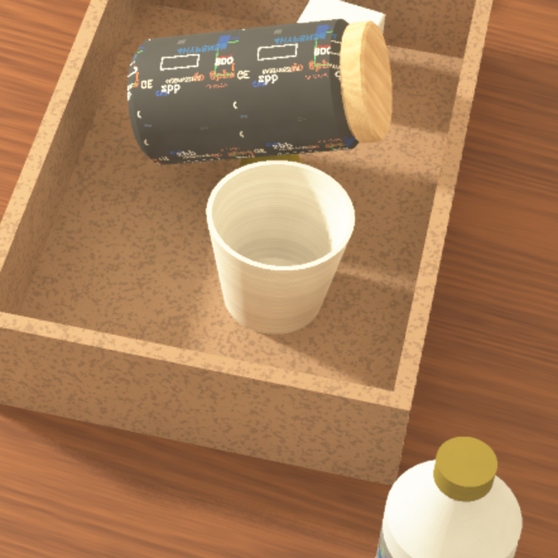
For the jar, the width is 0.079 m.
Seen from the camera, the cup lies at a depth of 1.193 m.
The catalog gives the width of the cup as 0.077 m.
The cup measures 0.077 m across.
